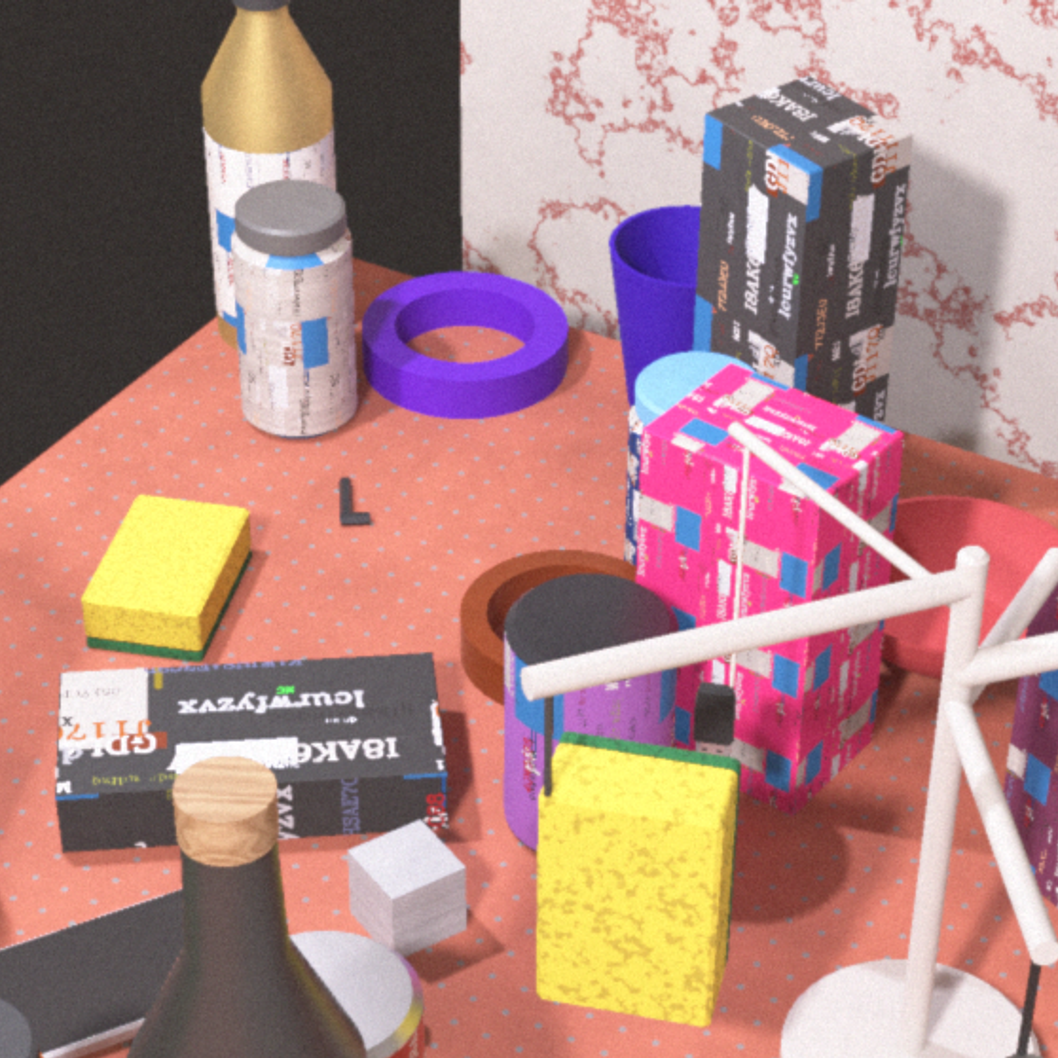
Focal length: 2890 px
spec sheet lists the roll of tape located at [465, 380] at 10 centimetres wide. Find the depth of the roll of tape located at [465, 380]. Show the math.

True size = 10.0 cm (from the question)
Opposite edges: (363, 345), (565, 345)
Size in the image = 565 - 363 = 202 px
Distance = focal length · true size / size in the image = 2890 · 10.0 / 202 = 143.1 cm
